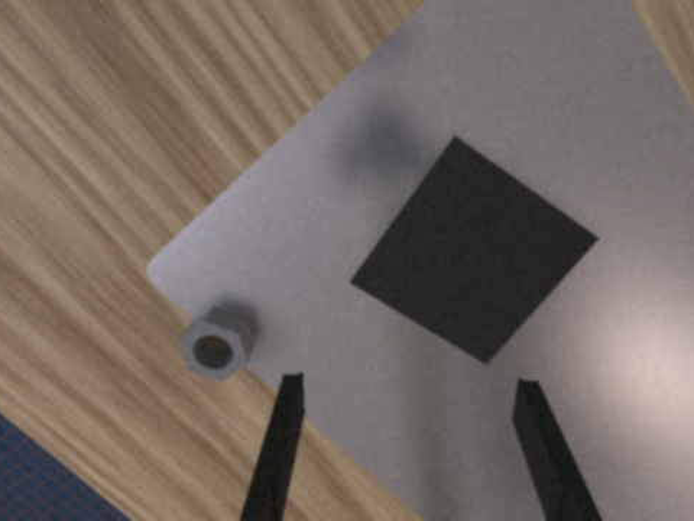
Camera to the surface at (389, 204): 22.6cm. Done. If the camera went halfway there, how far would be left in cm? That comes to 11.3cm.
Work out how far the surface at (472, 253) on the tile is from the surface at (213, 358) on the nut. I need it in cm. Straight line: 13.3cm.
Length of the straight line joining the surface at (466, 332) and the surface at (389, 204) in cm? Straight line: 7.4cm.
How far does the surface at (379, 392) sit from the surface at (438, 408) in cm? It comes to 3.3cm.
